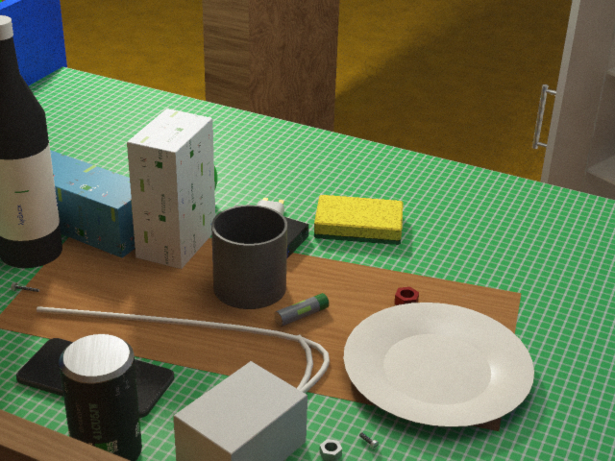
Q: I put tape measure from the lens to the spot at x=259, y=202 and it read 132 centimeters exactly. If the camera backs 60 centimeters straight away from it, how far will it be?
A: 192 centimeters.
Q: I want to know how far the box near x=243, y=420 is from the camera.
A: ~91 centimeters.
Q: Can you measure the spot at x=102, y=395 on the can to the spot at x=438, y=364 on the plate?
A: ~38 centimeters.
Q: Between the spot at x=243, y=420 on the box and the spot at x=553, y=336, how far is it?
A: ~41 centimeters.
